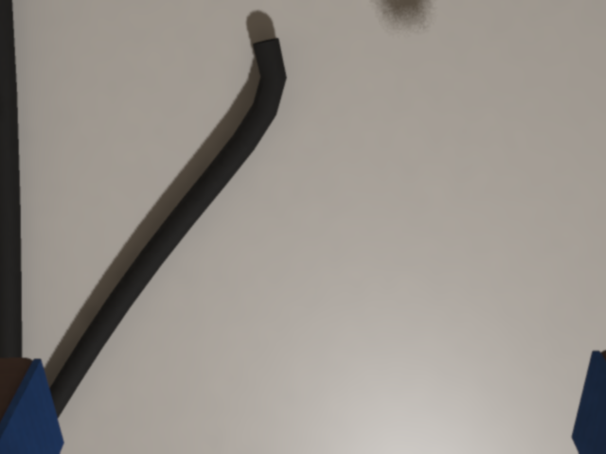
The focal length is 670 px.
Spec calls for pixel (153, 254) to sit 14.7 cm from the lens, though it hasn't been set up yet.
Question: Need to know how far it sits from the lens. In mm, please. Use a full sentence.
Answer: The camera is separated from pixel (153, 254) by 177 mm.

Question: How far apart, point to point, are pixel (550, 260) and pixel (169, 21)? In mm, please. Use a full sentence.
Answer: The straight-line distance between pixel (550, 260) and pixel (169, 21) is 124 mm.

